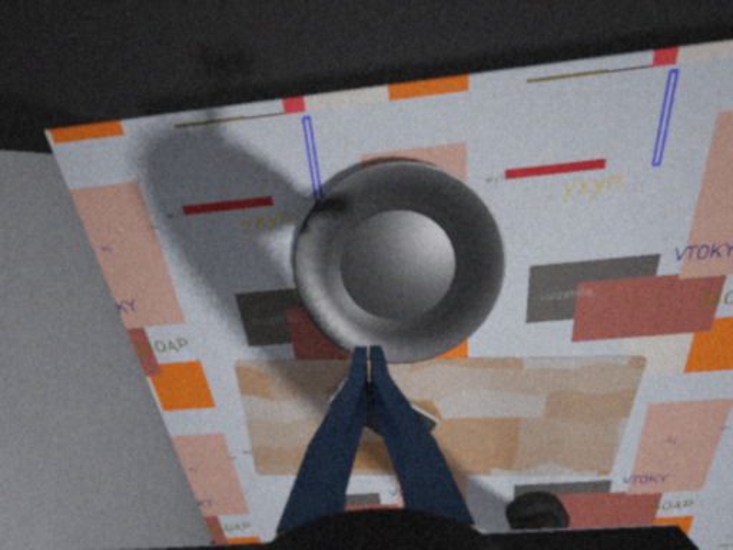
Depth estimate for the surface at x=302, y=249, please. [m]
0.32

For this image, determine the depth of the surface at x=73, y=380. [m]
0.48

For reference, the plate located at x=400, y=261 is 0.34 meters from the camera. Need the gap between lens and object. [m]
0.34

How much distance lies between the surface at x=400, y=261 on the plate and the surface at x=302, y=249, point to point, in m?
0.11

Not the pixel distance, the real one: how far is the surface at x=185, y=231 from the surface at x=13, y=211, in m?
0.33

